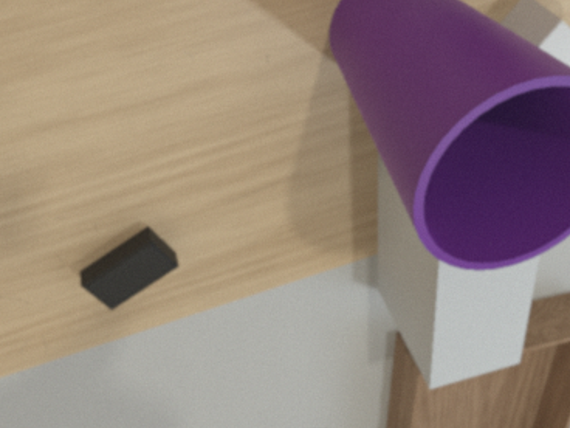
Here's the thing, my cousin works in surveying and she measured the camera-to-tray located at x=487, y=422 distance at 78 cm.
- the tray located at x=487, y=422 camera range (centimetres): 78
